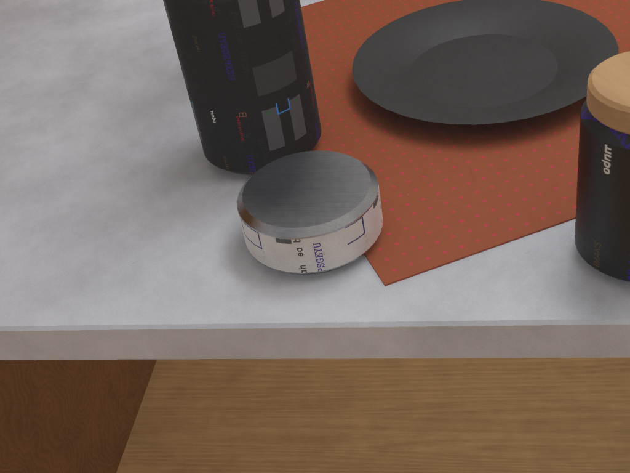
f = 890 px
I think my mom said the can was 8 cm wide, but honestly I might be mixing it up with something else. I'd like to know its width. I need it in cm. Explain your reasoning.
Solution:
Distance ≈ 51.6 cm
Edge pixels: (242, 229), (379, 195)
Apparent span = √((379 − 242)² + (229 − 195)²) = 141 px
Real span = distance × apparent span / focal length = 51.6 × 141 / 890 = 8.2 cm
